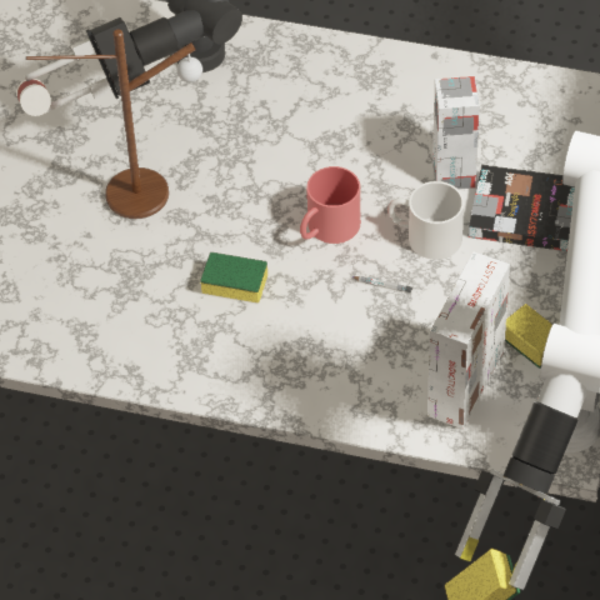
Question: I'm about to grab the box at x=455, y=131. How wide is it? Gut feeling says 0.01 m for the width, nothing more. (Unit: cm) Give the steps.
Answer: Distance ≈ 388.8 cm
Edge pixels: (434, 131), (478, 132)
Size in the image = √((478 − 434)² + (132 − 131)²) = 44 px
Focal length ≈ 2450 px
Real size = distance × size in the image ÷ focal length = 388.8 × 44 ÷ 2450 = 7.0 cm
